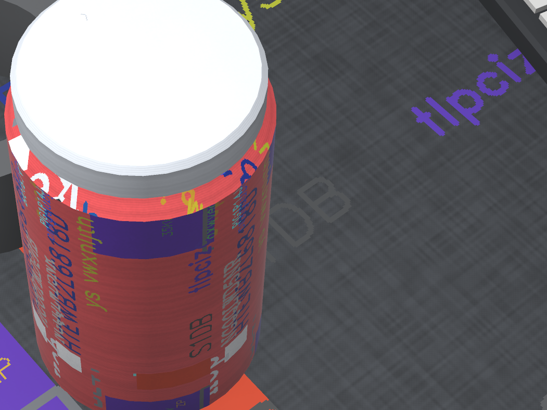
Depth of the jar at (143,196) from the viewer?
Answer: 0.46 metres
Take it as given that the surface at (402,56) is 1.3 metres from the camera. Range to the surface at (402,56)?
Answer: 1.3 metres
